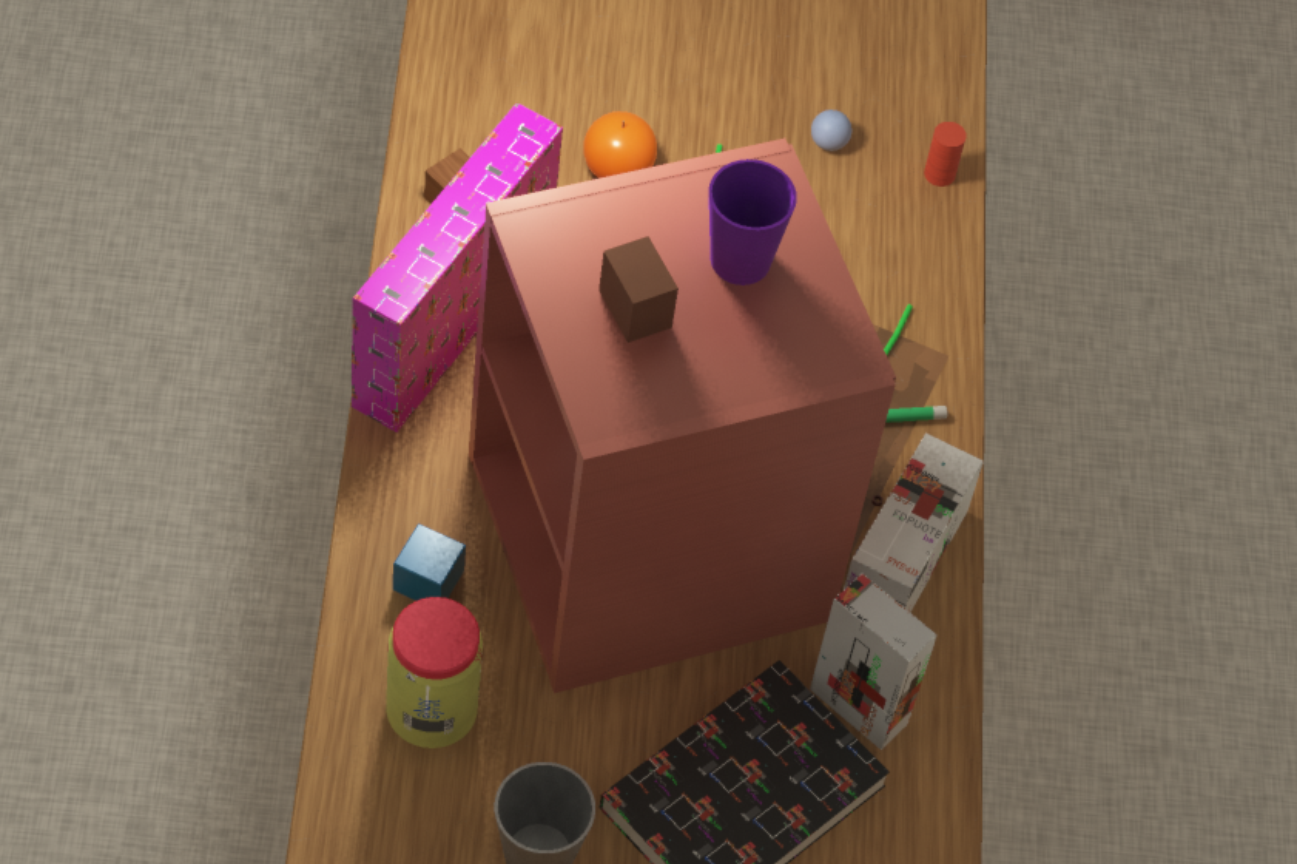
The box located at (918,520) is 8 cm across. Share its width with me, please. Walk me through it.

True size = 8.0 cm, as given
No estimate is needed, so the answer is 8.0 cm.
